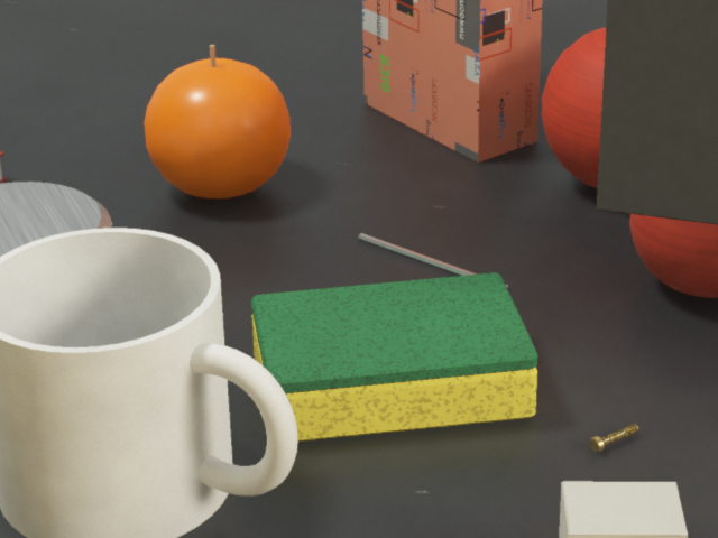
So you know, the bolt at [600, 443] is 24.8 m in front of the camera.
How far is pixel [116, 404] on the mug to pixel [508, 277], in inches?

Roughly 9.4 inches.

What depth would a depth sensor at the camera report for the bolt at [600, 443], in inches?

It looks closer to 24.8 inches, so I'd double-check that 24.8 m.

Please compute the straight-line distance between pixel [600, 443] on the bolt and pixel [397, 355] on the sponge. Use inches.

Roughly 3.1 inches.

